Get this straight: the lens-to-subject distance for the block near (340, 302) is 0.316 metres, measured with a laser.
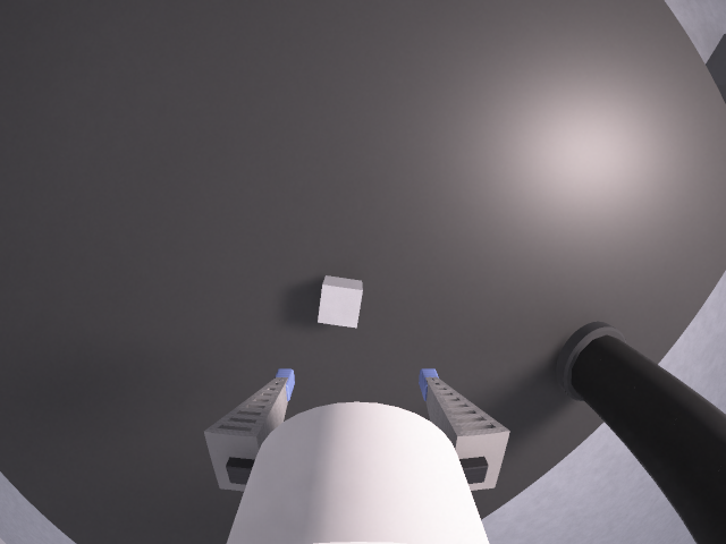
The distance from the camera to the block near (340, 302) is 0.316 metres.
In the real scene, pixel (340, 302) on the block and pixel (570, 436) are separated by 0.373 metres, point to point.
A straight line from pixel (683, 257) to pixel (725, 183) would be 0.155 metres long.
